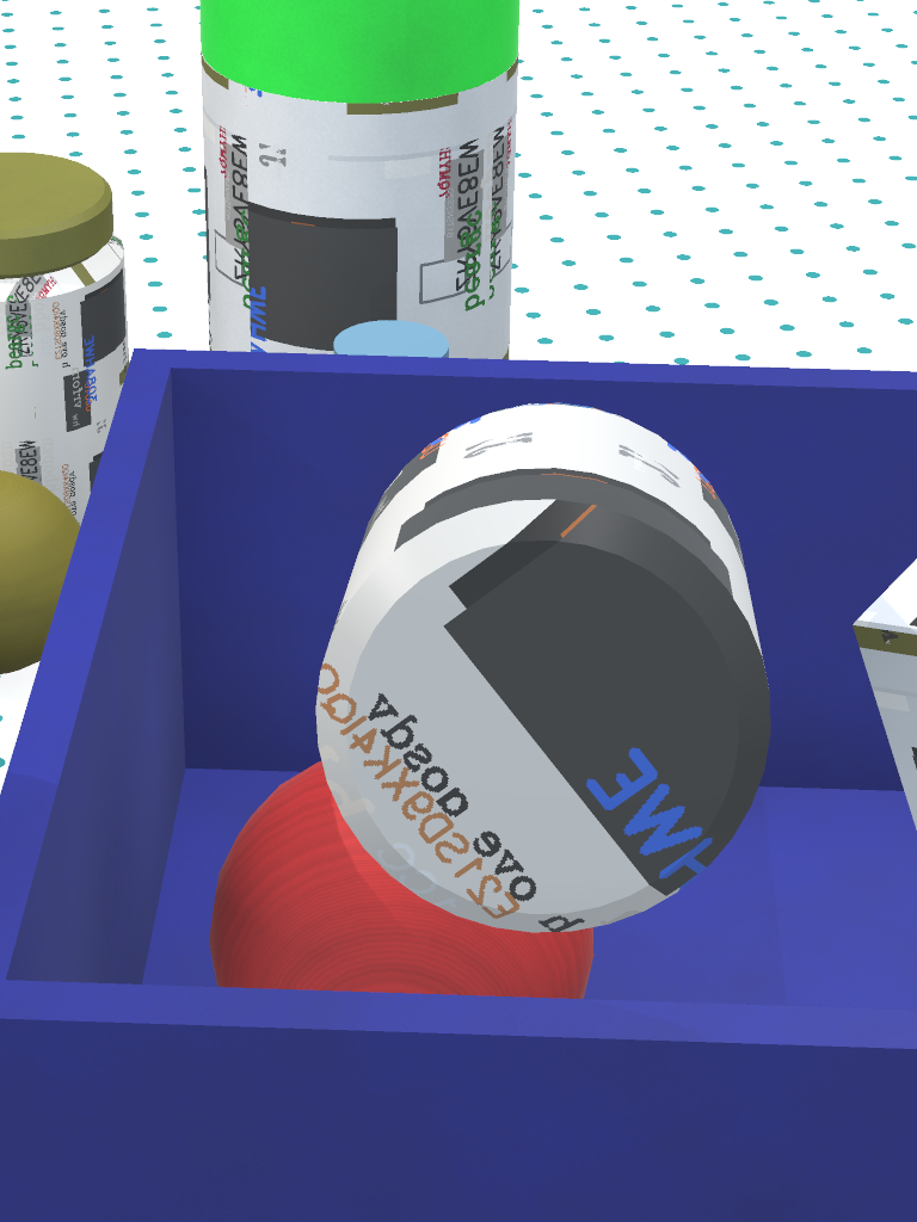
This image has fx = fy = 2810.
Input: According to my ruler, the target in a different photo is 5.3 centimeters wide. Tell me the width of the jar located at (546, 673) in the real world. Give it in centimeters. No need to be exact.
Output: The physical width of the jar located at (546, 673) comes out to 8 centimeters.
